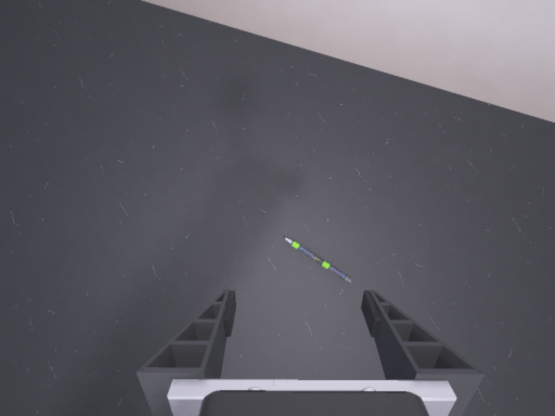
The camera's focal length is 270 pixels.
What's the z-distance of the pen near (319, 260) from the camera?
384 mm
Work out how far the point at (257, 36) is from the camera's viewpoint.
456 mm
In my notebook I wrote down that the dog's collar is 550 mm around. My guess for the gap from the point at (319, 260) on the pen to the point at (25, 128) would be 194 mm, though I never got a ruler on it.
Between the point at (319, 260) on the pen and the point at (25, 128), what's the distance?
522 mm
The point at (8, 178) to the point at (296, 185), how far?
460 mm
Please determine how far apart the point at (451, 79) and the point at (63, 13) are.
813 mm
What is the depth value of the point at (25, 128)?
438 mm
